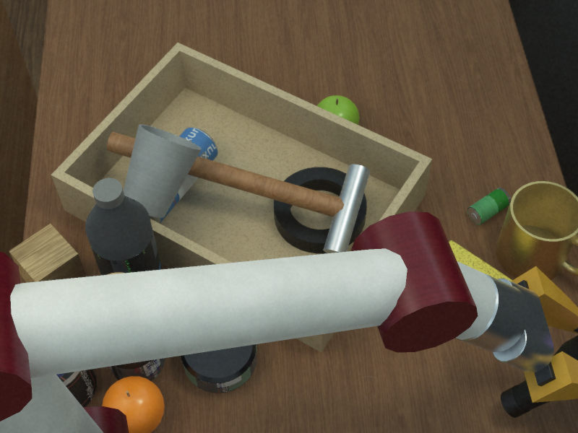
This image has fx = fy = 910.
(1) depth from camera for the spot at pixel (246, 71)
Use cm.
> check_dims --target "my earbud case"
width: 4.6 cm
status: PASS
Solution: I'd say 128.9 cm.
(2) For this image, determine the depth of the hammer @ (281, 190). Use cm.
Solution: Its depth is about 108.4 cm.
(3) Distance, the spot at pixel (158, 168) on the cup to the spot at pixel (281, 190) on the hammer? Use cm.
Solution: Just about 15.2 cm.
